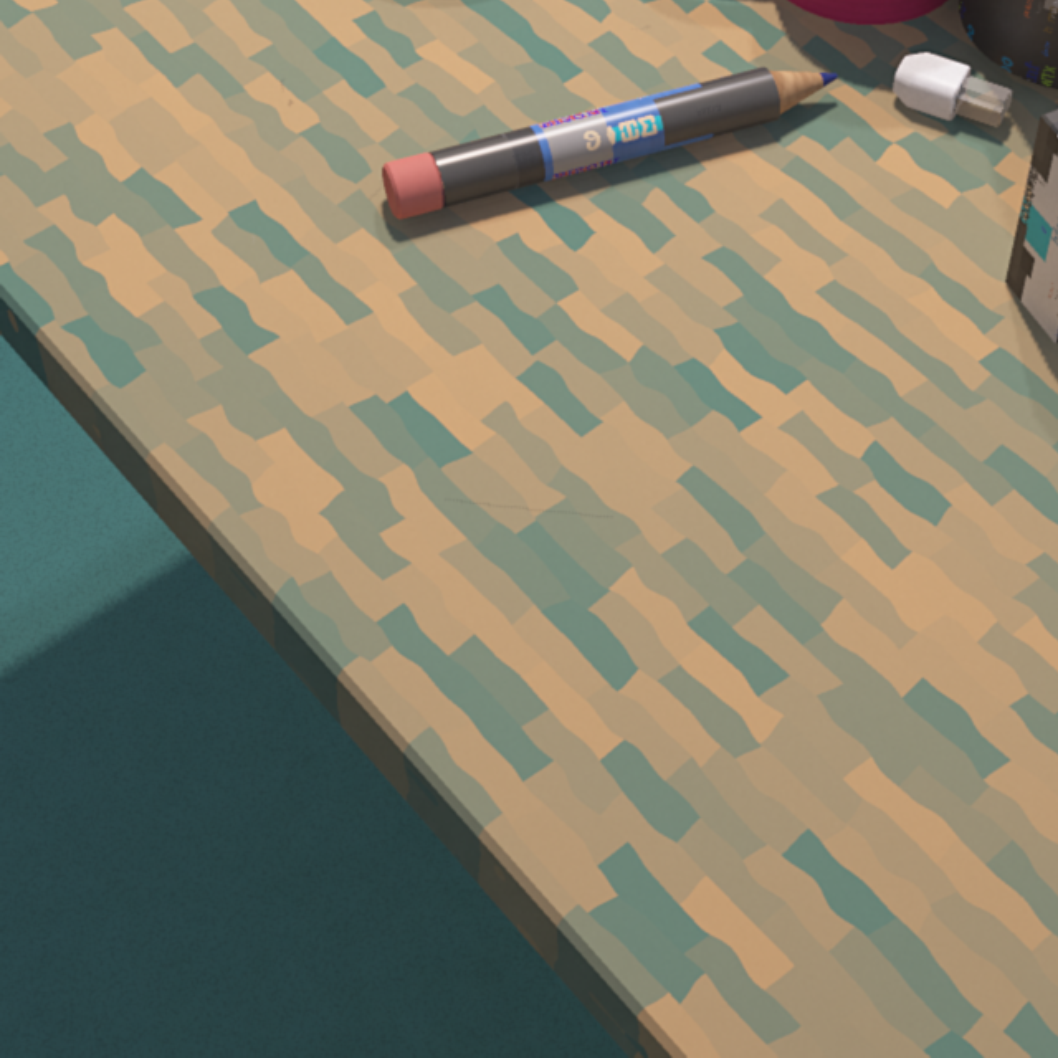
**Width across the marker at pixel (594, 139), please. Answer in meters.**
That'd be about 0.017 m.

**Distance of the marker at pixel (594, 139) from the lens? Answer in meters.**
About 0.675 m.

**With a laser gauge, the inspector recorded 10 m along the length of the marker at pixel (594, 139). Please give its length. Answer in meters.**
That 10 m doesn't fit this picture. I'd estimate 0.15 m.

